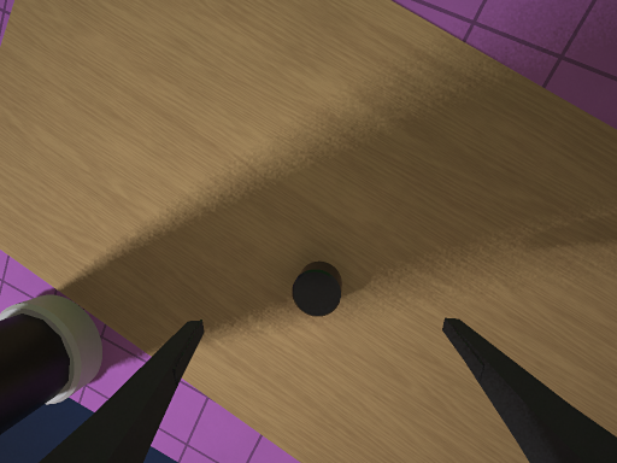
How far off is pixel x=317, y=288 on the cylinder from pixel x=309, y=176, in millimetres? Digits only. 76
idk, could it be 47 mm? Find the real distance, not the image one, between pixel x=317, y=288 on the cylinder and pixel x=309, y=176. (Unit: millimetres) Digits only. 76
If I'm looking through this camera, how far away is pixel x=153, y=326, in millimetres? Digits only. 220
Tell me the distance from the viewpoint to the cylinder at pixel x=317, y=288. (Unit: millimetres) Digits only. 169
